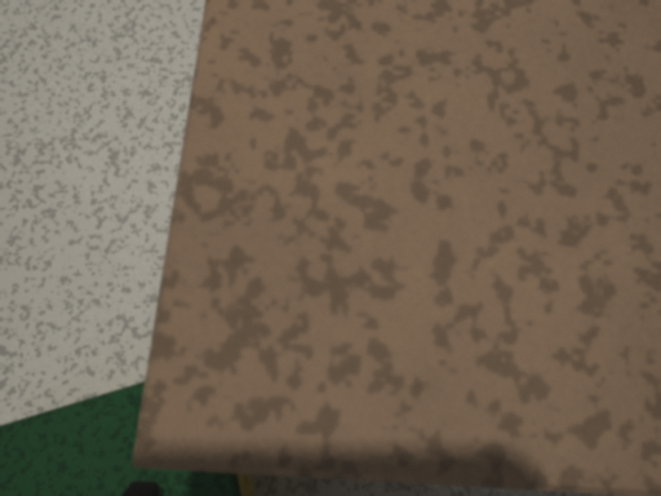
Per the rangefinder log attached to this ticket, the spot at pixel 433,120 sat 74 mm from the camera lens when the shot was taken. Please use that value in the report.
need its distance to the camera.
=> 74 mm.
